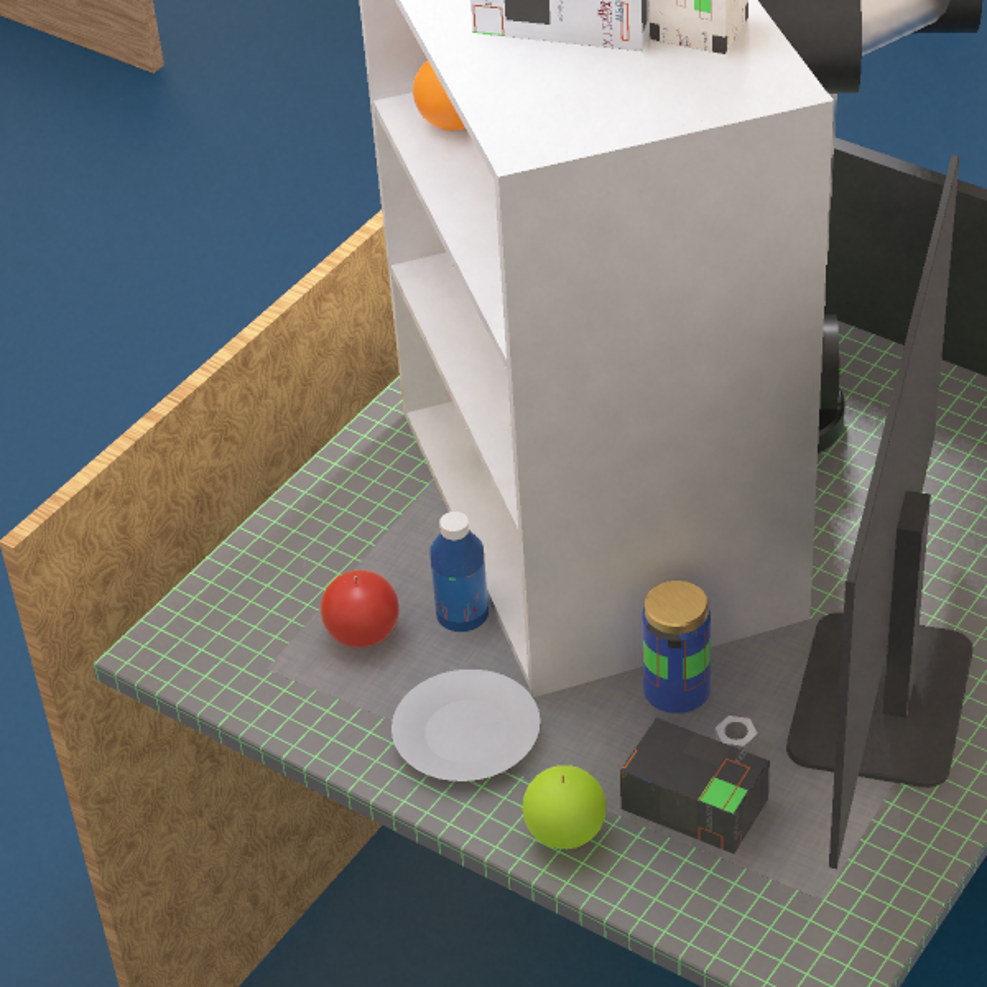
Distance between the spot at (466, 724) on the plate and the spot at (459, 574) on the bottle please about 16cm
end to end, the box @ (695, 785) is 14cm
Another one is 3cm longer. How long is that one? 17cm
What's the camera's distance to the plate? about 257cm
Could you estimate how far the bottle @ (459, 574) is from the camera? about 261cm
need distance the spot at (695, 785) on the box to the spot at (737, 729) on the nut about 14cm
